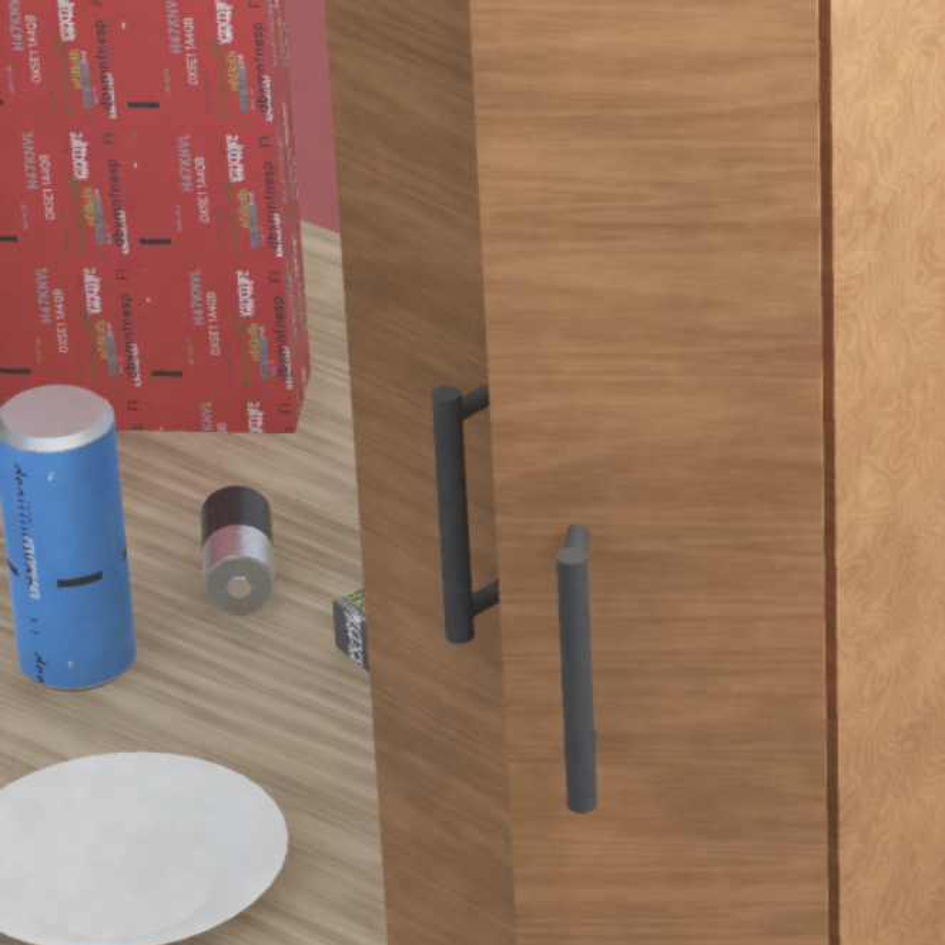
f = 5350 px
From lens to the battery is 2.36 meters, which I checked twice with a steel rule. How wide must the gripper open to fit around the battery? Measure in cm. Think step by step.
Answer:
Distance = 236.0 cm (from the question)
Endpoints: (203, 552), (273, 549)
Span in the image = √((273 - 203)² + (552 - 549)²) = 70 px
Actual span = distance · span in the image / focal length = 236.0 · 70 / 5350 = 3.1 cm
